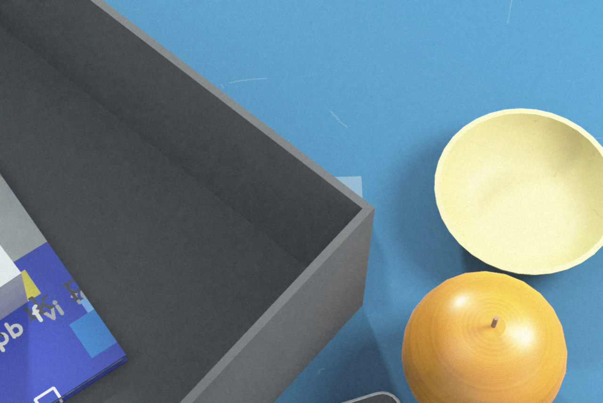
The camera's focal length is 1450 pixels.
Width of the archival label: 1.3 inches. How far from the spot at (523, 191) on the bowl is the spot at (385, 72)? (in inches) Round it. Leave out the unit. 4
